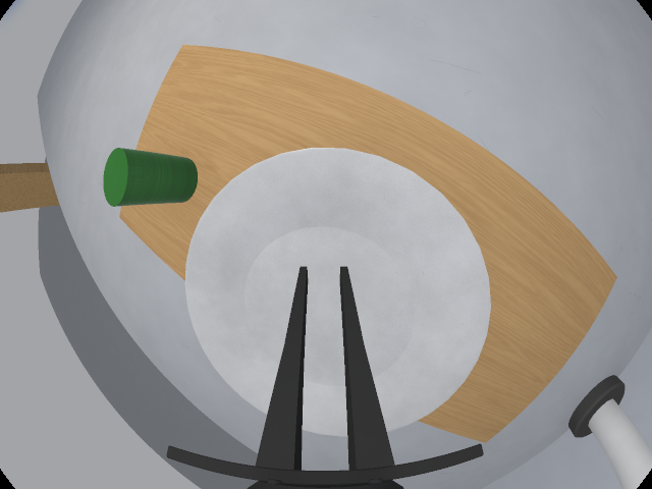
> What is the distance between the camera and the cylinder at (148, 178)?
roughly 13.7 centimeters
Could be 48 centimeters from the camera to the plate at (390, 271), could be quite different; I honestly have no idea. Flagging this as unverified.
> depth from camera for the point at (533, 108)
roughly 11.7 centimeters
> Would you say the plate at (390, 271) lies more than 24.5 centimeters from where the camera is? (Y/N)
N
